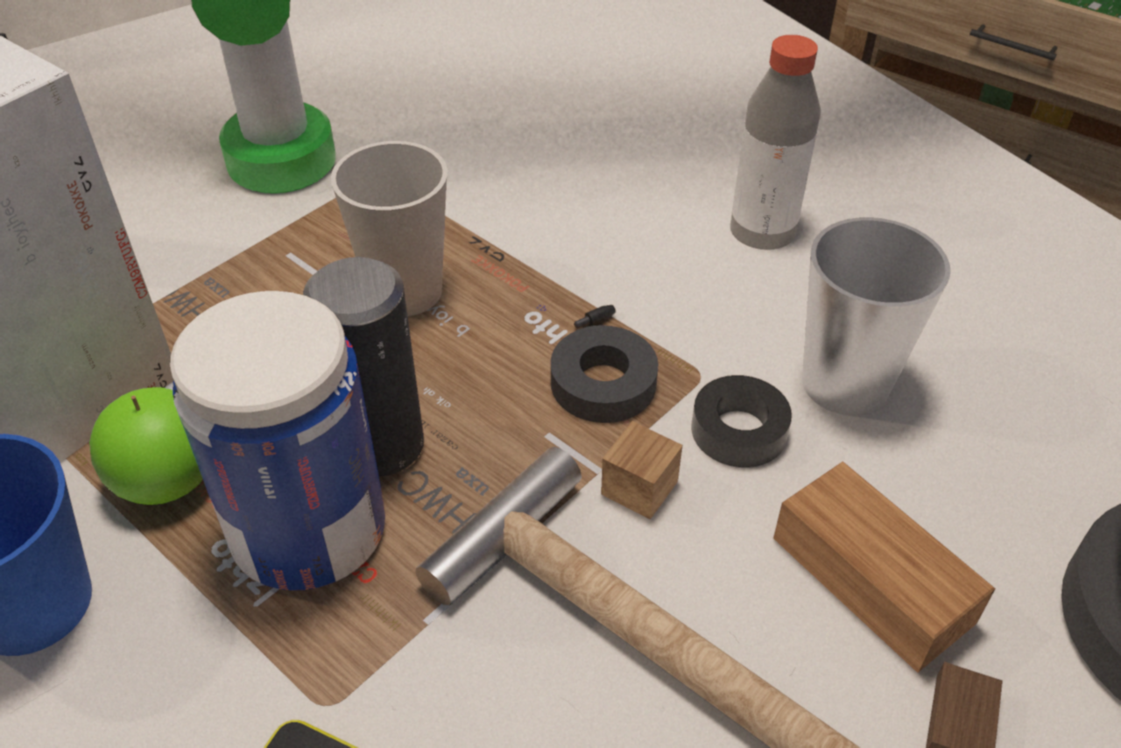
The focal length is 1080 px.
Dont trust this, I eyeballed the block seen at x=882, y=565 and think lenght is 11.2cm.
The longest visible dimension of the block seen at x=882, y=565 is 11cm.
